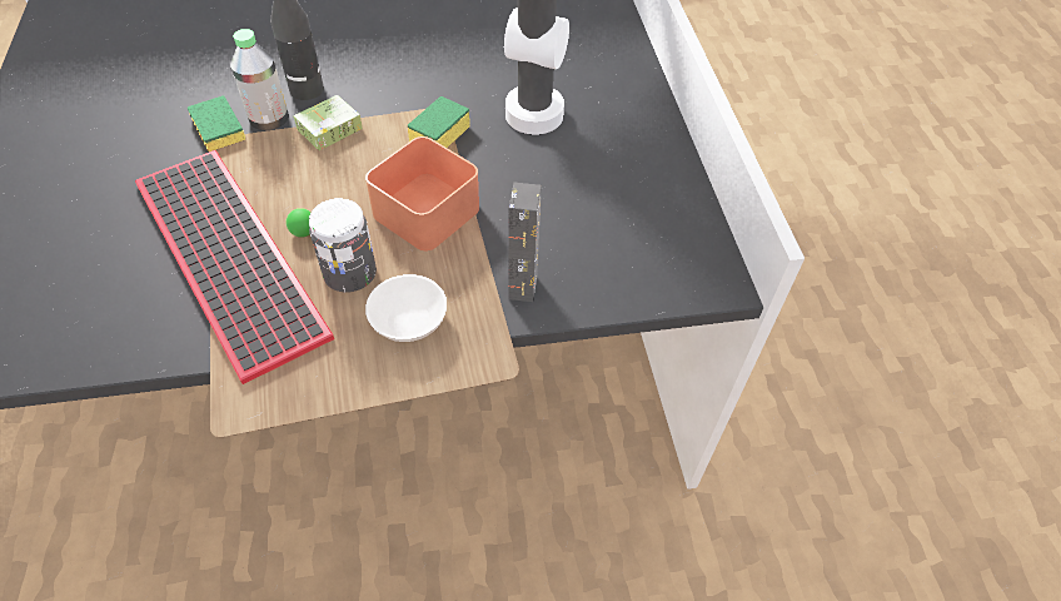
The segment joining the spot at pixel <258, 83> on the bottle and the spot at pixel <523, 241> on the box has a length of 0.553 m.
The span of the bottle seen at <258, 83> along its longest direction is 0.164 m.
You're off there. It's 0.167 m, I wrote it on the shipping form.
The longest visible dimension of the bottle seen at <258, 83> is 0.167 m.
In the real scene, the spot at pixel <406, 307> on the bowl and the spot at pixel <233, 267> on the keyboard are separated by 0.261 m, point to point.
